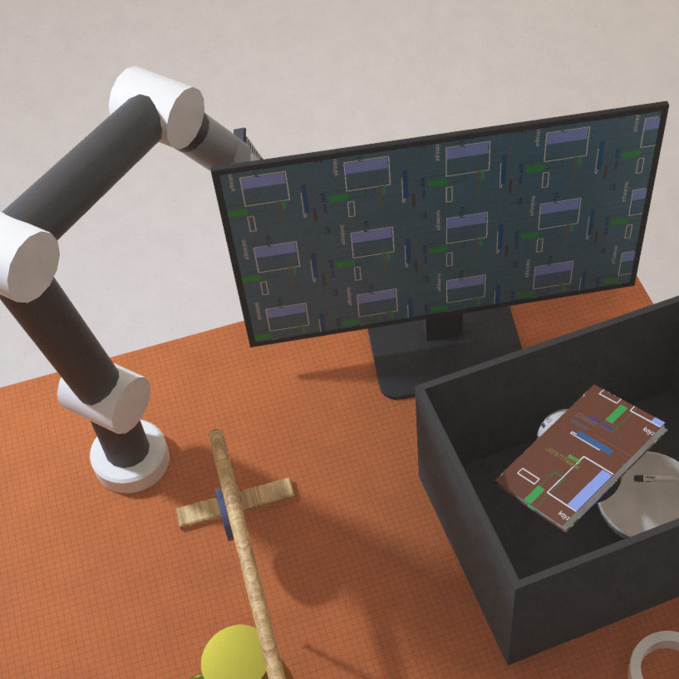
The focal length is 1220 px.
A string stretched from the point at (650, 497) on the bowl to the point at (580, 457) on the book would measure 0.23 meters.
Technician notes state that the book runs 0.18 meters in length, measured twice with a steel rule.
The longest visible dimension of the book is 0.18 meters.
